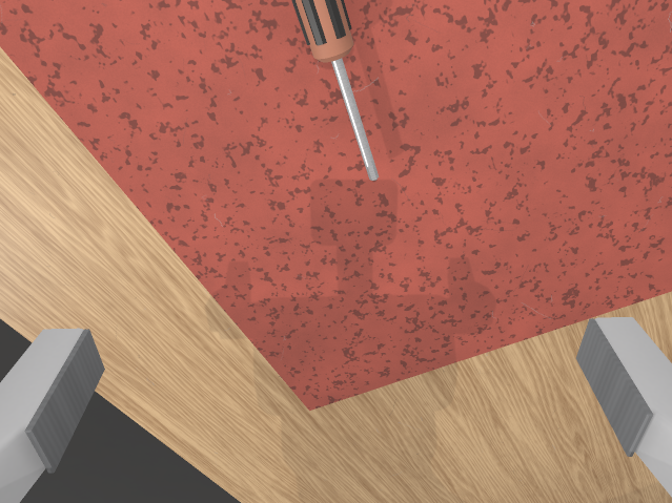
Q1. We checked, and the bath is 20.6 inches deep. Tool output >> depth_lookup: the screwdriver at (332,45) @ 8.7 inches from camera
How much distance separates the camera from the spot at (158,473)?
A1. 72.4 inches

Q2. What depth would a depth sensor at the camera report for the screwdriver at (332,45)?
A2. 8.7 inches

